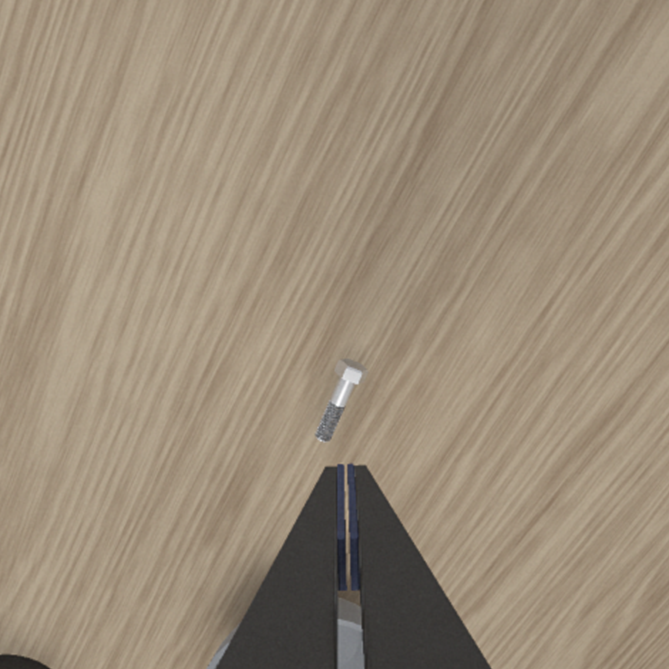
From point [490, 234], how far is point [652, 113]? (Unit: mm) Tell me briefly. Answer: From point [490, 234] to point [652, 113] it is 77 millimetres.
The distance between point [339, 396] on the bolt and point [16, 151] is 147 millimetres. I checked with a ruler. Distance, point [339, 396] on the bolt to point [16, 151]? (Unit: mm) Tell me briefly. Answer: From point [339, 396] on the bolt to point [16, 151] it is 147 millimetres.
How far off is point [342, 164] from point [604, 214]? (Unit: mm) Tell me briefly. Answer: Measured point to point, point [604, 214] and point [342, 164] are 103 millimetres apart.
